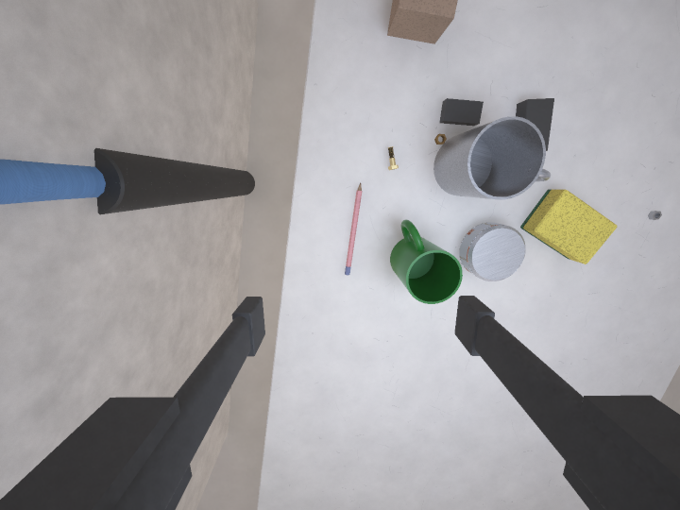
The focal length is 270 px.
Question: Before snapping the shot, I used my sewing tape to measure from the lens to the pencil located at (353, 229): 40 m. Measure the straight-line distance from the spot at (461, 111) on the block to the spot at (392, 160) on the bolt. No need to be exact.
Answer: 11 cm

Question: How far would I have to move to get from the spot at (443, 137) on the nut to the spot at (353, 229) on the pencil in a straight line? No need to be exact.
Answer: 18 cm

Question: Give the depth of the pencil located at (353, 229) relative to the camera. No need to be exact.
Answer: It looks closer to 40 cm, so I'd double-check that 40 m.

